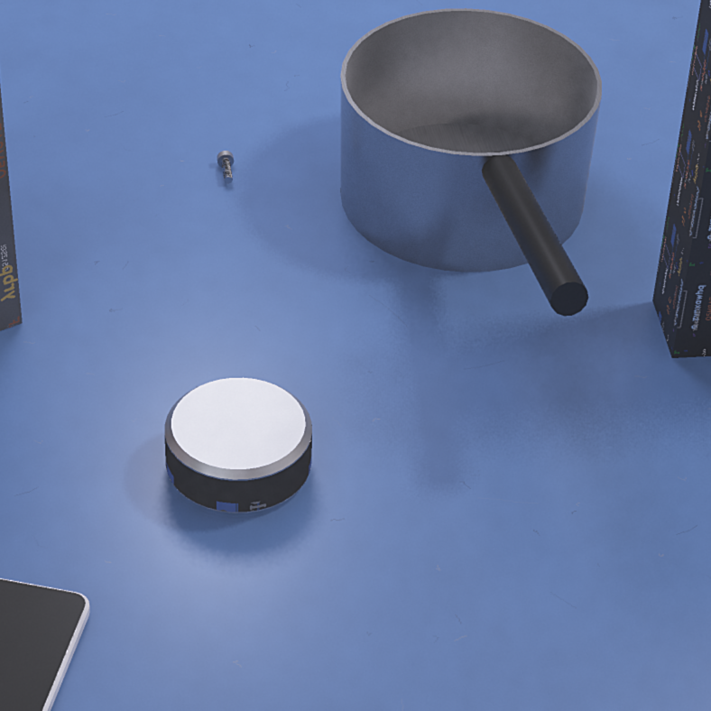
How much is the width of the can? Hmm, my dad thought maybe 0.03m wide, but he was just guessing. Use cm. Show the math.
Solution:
Depth ≈ 122.0 cm
Endpoints: (165, 445), (311, 445)
Apparent span = 311 - 165 = 146 px
Focal length ≈ 2140 px
Real span = depth × apparent span / focal length = 122.0 × 146 / 2140 = 8.3 cm
